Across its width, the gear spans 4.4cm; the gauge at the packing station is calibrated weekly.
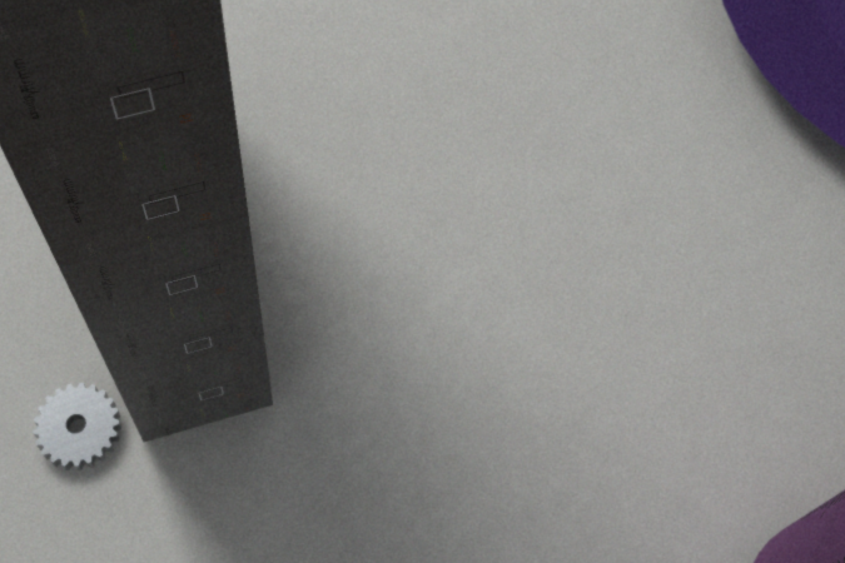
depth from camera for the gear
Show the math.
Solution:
Actual size = 4.4 cm, as given
Edges: (38, 426), (120, 426)
Apparent size = 120 − 38 = 82 px
Focal length ≈ 1150 px
Depth = focal length × actual size / apparent size = 1150 × 4.4 / 82 = 61.7 cm
